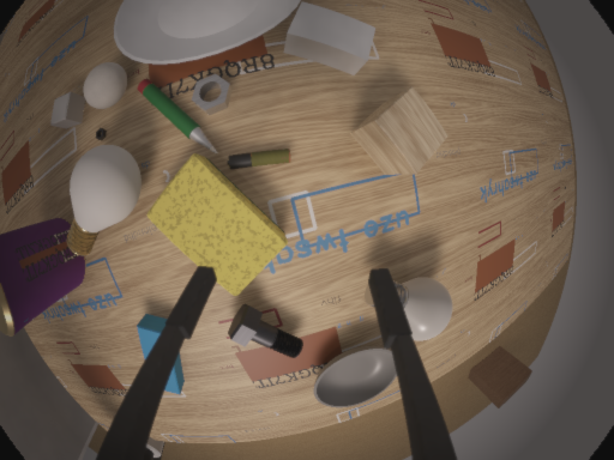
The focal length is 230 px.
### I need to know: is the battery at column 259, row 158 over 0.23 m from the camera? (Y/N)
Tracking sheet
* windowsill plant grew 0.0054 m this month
N

